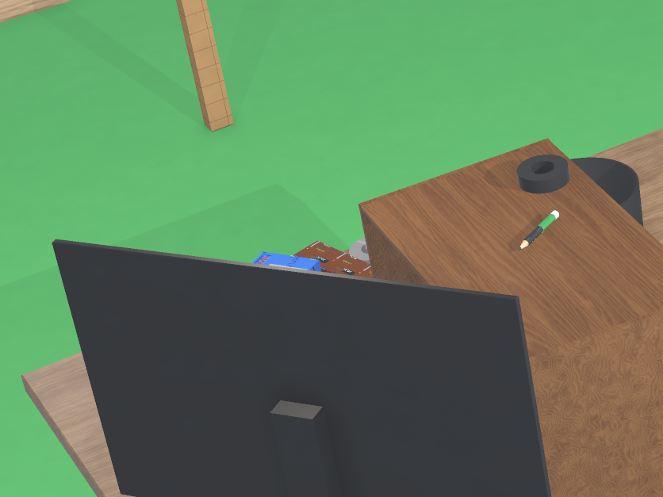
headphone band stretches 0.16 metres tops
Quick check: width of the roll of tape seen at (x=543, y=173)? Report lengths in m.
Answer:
around 0.06 metres
